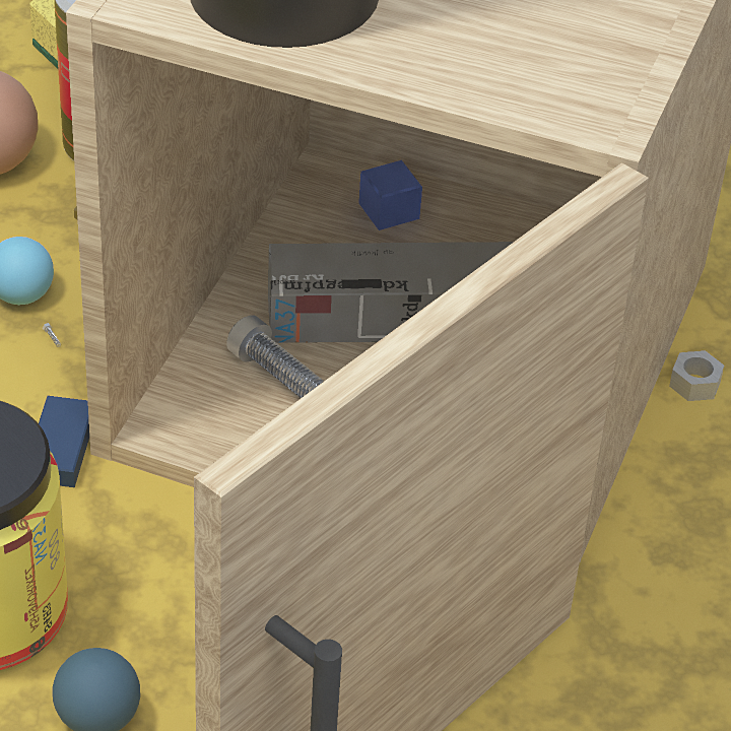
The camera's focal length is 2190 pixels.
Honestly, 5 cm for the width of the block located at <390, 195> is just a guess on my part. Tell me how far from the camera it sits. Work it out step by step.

Actual span ≈ 4.0 cm
Edge pixels: (360, 203), (421, 186)
Span in pixels = √((421 − 360)² + (203 − 186)²) = 63 px
Distance from the camera = focal length × actual span ÷ span in pixels = 2190 × 4.0 ÷ 63 = 139.0 cm
